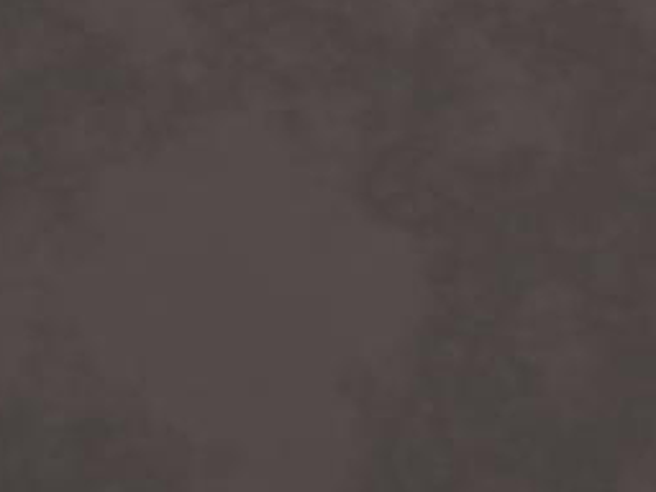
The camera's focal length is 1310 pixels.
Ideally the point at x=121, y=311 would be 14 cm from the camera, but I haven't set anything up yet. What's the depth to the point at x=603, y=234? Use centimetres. 19.4 cm.
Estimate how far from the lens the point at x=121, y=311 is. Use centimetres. 18.2 cm.
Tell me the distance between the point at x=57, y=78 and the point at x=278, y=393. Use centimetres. 6.3 cm.
